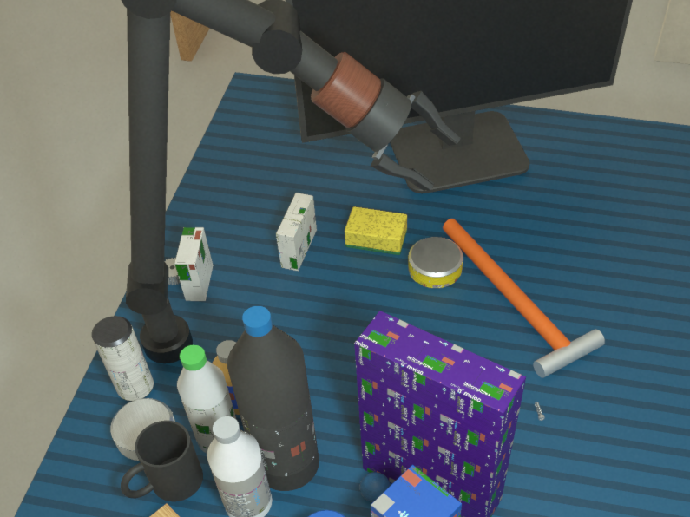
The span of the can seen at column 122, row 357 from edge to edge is 5.1 centimetres.
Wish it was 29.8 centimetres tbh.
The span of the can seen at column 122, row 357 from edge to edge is 5.1 centimetres.
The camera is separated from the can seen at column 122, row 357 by 117.2 centimetres.
